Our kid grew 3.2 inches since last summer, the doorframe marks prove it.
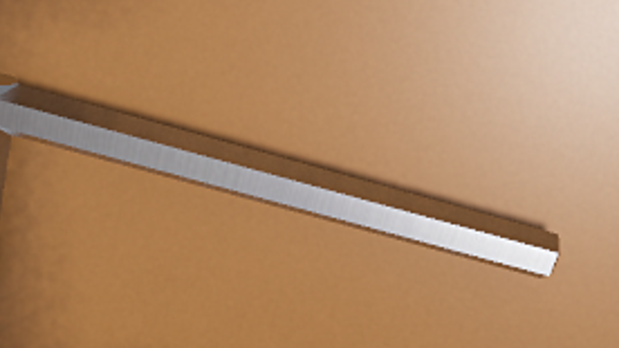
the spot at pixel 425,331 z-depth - 4.8 inches.
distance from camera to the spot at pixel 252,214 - 4.7 inches.
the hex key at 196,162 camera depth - 4.3 inches.
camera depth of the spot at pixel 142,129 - 4.4 inches.
